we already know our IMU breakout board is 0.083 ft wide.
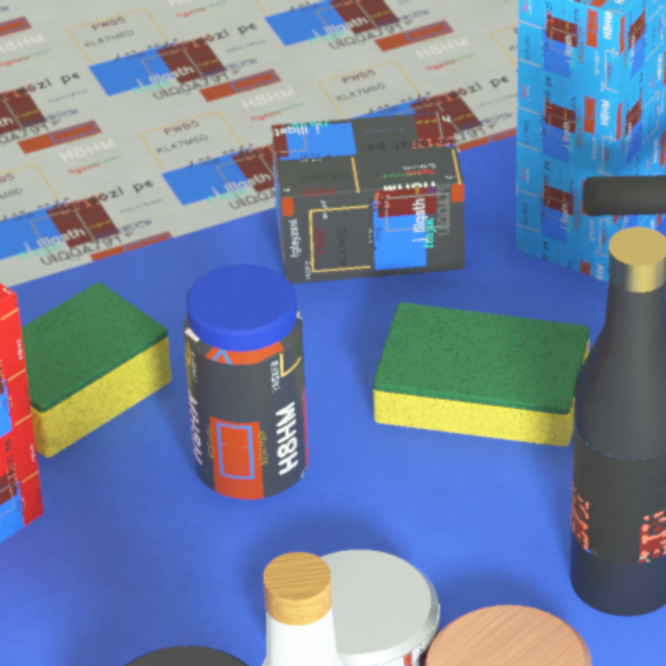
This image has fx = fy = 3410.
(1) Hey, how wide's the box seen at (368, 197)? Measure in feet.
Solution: 0.4 ft
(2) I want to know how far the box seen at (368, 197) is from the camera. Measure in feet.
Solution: 6.5 ft
